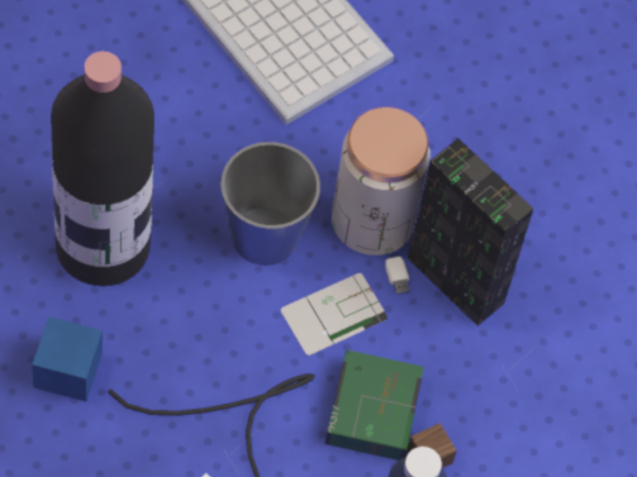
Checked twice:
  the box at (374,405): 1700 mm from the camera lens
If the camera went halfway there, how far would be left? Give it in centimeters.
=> 85 centimeters
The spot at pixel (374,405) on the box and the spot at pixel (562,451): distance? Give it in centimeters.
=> around 13 centimeters
